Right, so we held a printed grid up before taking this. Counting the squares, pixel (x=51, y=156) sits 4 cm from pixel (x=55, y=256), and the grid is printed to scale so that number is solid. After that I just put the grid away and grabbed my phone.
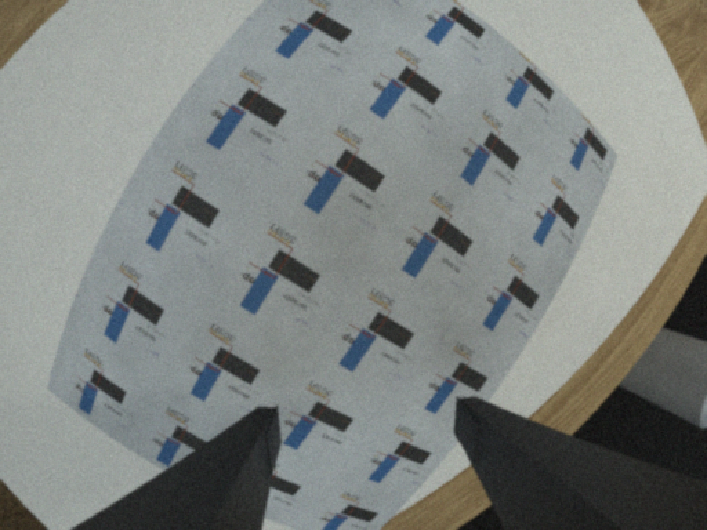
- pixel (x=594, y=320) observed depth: 14 cm.
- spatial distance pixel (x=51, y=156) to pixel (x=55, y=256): 4 cm.
